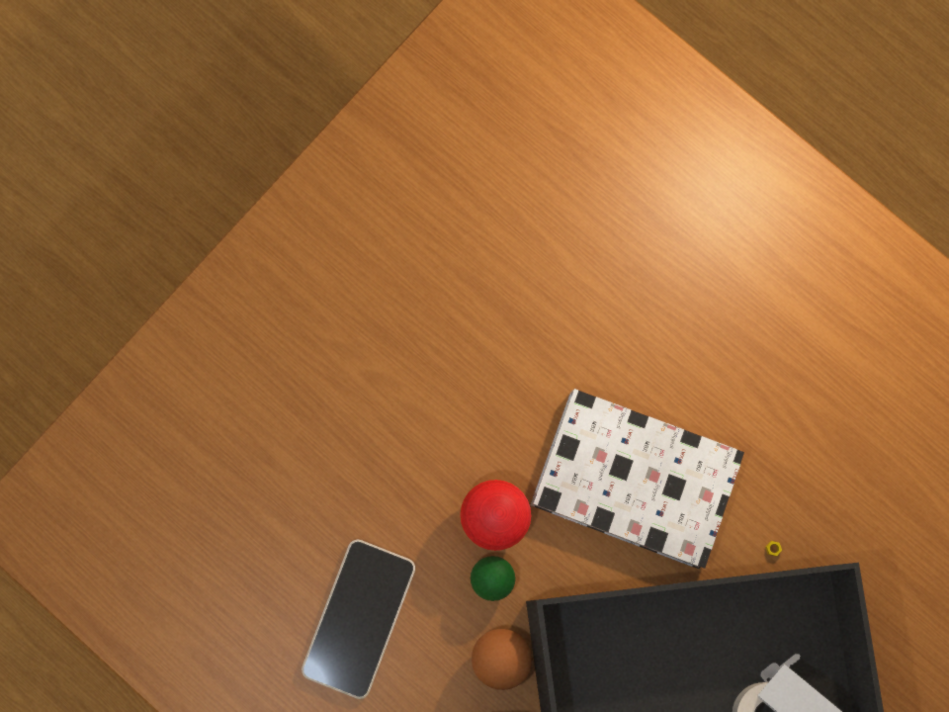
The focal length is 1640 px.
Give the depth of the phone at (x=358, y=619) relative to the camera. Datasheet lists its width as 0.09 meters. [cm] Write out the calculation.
True span = 9.0 cm, as given
Edges: (326, 606), (390, 631)
Apparent span = √((390 - 326)² + (631 - 606)²) = 69 px
Distance from the camera = focal length × true span / apparent span = 1640 × 9.0 / 69 = 213.9 cm
